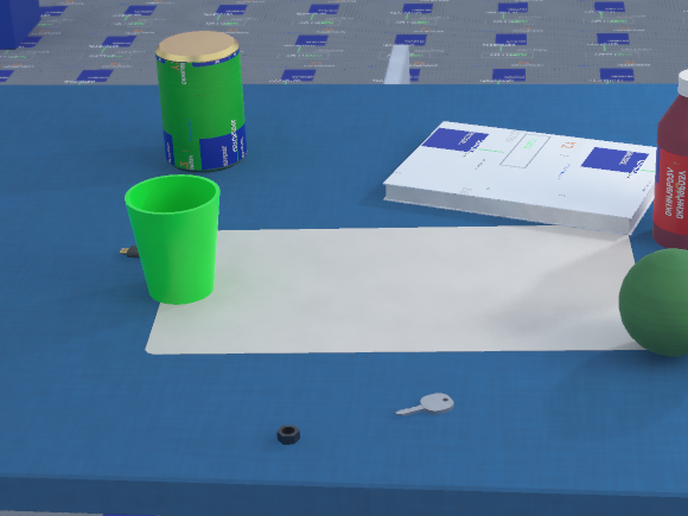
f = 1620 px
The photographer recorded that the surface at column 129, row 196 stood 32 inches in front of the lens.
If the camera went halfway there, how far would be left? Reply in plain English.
That comes to 16 inches.

